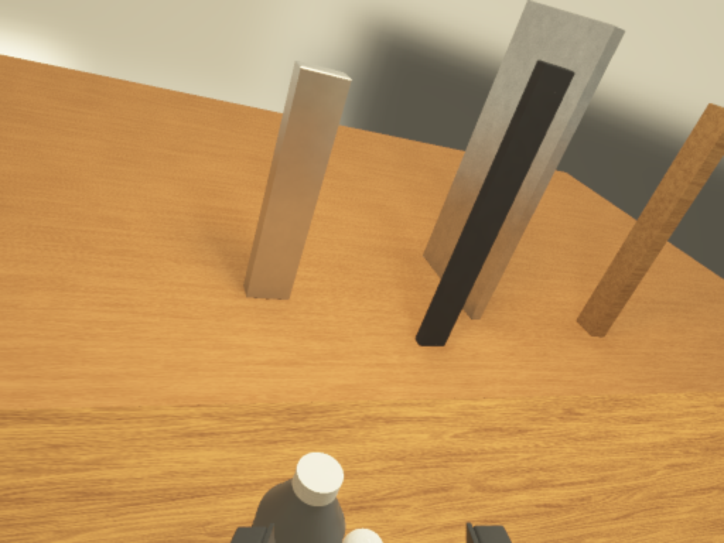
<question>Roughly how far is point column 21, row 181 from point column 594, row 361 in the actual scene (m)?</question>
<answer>Approx. 2.8 metres.</answer>
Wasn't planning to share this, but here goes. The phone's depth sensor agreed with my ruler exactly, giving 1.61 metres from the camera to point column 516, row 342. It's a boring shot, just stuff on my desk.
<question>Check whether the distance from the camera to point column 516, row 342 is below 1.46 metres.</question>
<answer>Nope.</answer>
